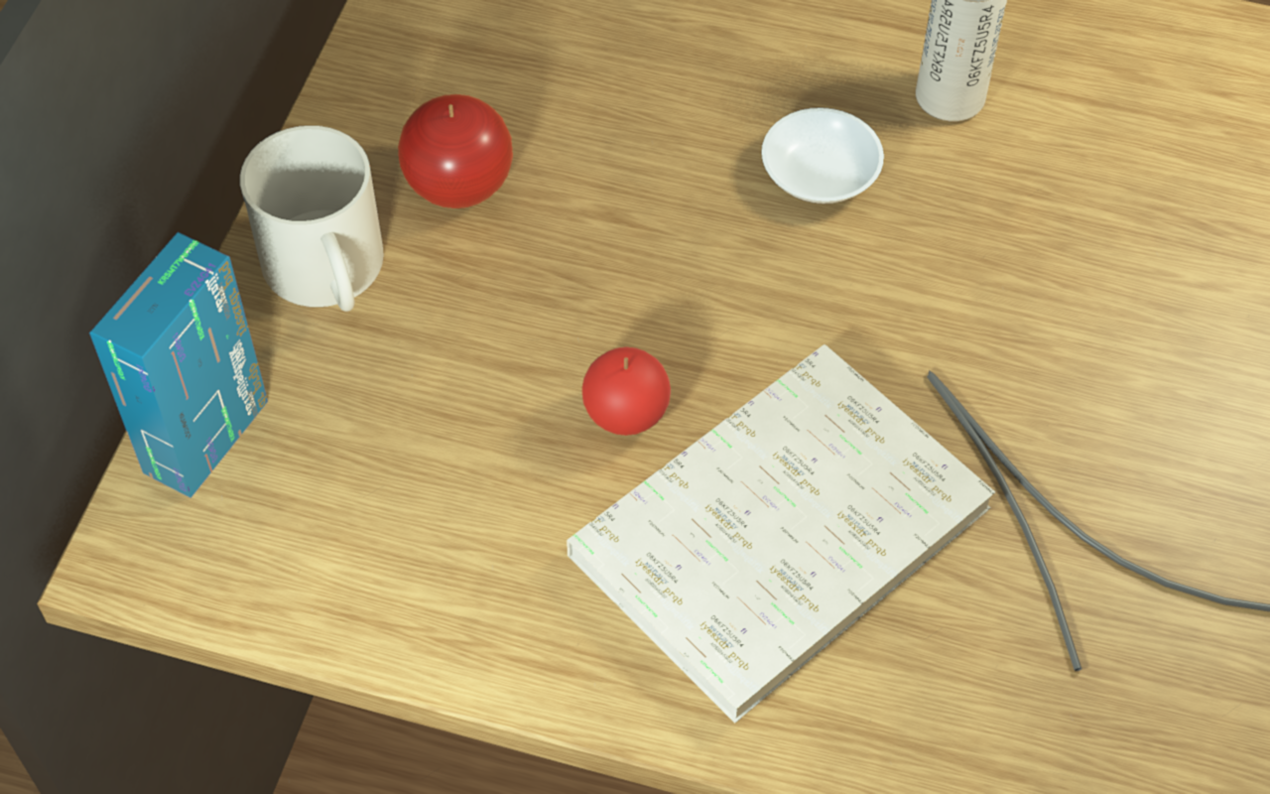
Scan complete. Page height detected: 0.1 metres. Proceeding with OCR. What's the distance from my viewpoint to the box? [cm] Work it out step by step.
Real span ≈ 10.0 cm
Edge pixels: (112, 392), (251, 339)
Span in pixels = √((251 - 112)² + (392 - 339)²) = 149 px
Focal length ≈ 2030 px
Distance = focal length × real span / span in pixels = 2030 × 10.0 / 149 = 136.2 cm
